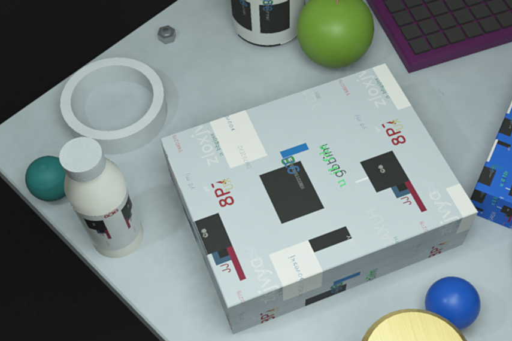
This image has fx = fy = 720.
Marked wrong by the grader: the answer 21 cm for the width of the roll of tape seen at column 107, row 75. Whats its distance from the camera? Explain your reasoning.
Physical size ≈ 9.2 cm
Edges: (66, 122), (163, 89)
Apparent size = sqrt((163 - 66)^2 + (122 - 89)^2) = 102 px
Distance = focal length * physical size / apparent size = 720 * 9.2 / 102 = 64.9 cm
